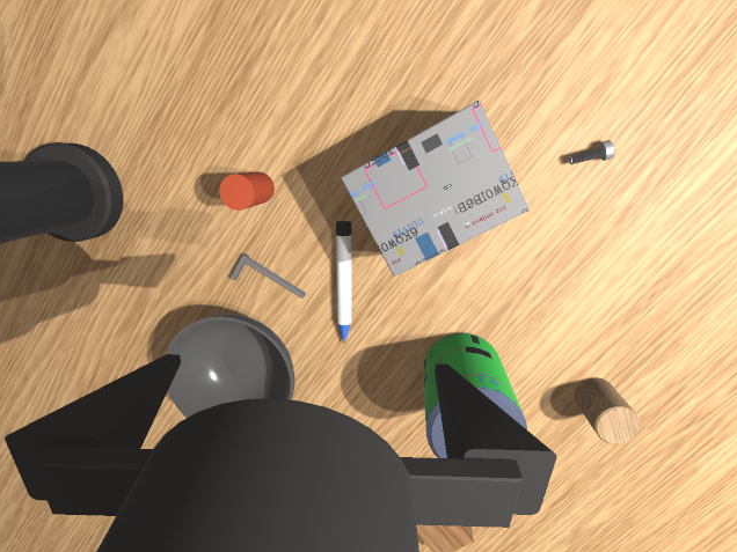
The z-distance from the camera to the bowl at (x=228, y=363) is 0.451 meters.
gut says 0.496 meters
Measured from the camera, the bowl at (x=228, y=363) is 0.451 meters away.
